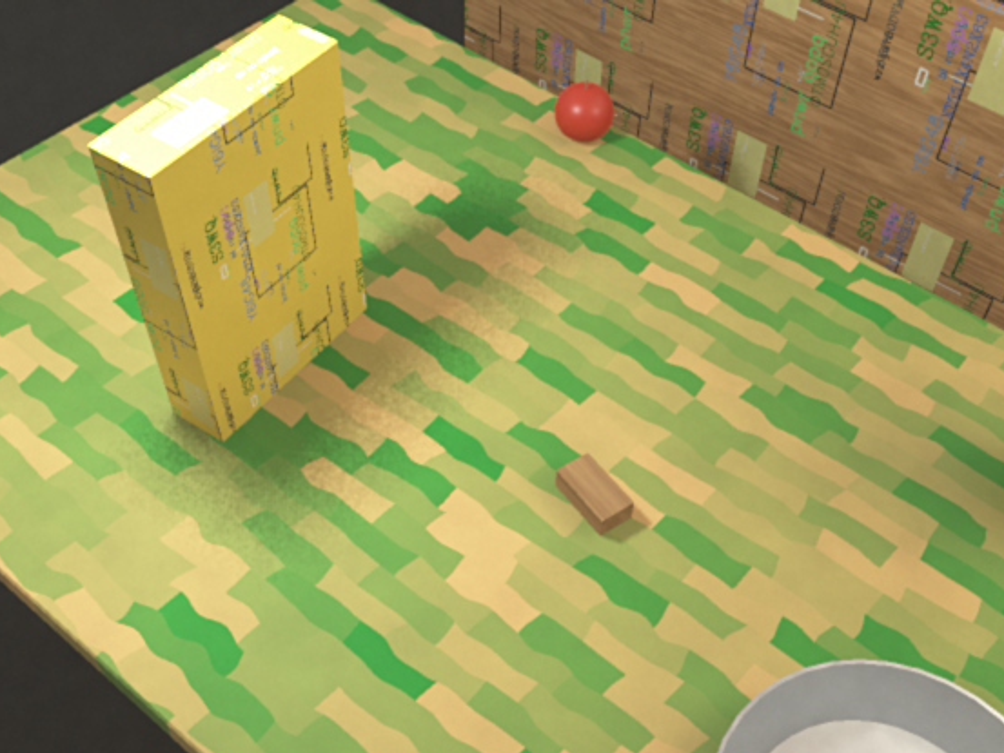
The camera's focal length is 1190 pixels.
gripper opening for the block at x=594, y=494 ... 37mm
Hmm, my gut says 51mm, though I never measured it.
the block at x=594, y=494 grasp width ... 37mm
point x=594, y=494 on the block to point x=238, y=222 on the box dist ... 343mm
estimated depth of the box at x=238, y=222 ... 879mm
